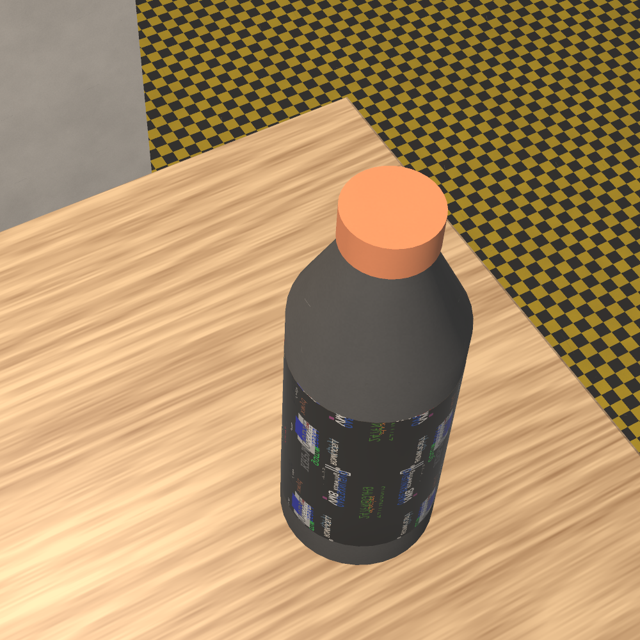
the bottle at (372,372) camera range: 38 centimeters
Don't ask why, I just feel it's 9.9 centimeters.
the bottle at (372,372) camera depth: 38 centimeters
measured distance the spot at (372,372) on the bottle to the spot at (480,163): 118.4 centimeters
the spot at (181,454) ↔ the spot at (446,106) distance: 115 centimeters
